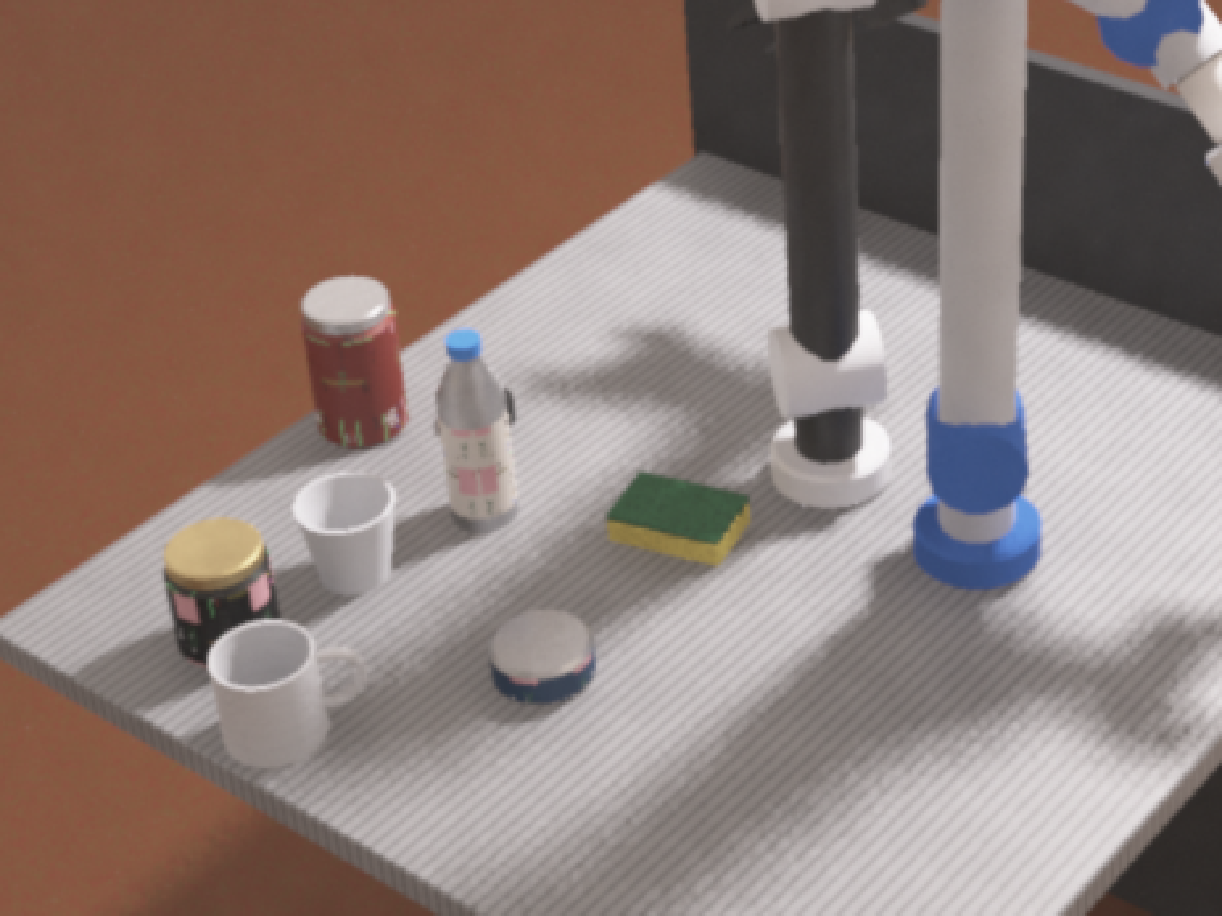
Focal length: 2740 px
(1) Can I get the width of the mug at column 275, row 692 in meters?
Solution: 0.12 m.
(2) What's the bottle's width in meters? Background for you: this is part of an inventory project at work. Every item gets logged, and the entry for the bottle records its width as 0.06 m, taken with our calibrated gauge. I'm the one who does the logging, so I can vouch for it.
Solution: 0.06 m.
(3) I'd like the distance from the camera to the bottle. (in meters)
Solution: 2.5 m.
